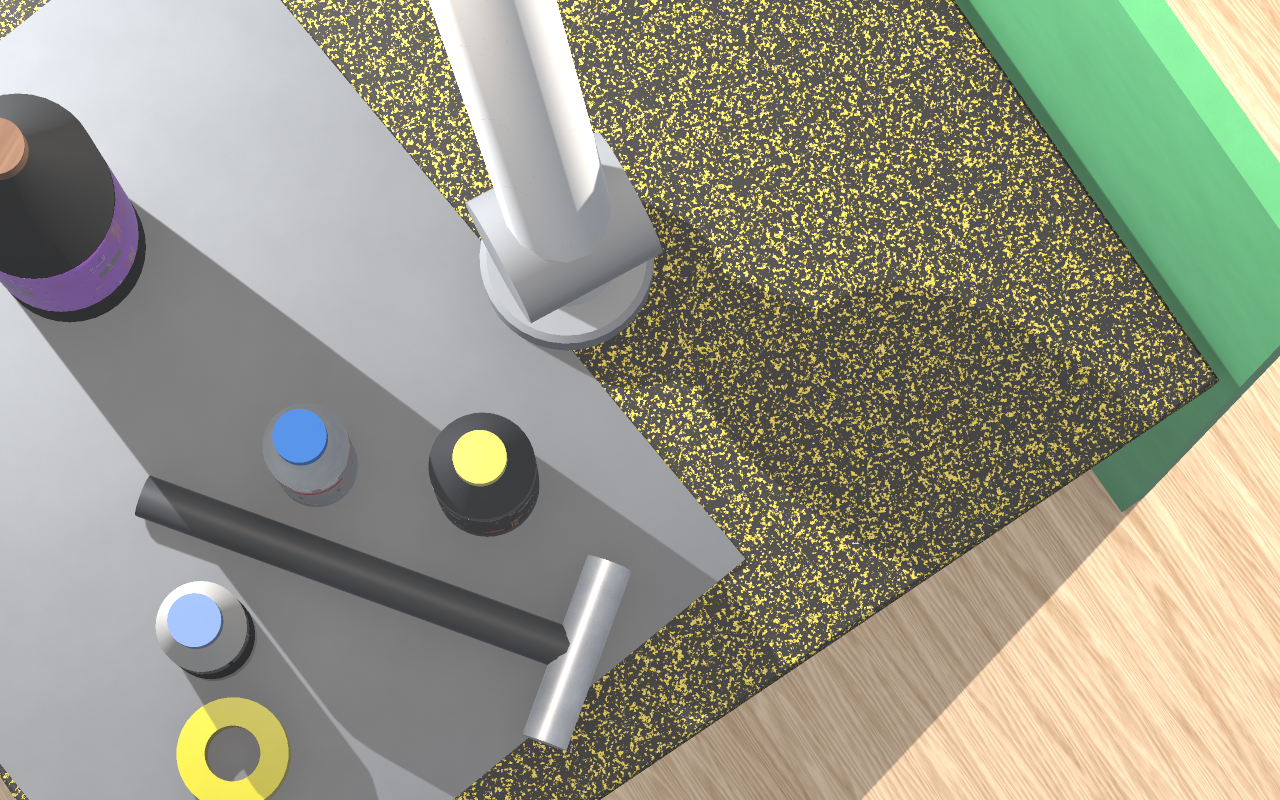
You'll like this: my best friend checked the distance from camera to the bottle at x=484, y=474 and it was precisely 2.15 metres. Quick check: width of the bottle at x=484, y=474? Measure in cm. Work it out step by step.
Depth = 215.0 cm (your figure)
Edge pixels: (433, 487), (535, 462)
Size in pixels = sqrt((535 - 433)^2 + (487 - 462)^2) = 105 px
Focal length ≈ 4500 px
True size = depth * size in pixels / focal length = 215.0 * 105 / 4500 = 5.0 cm
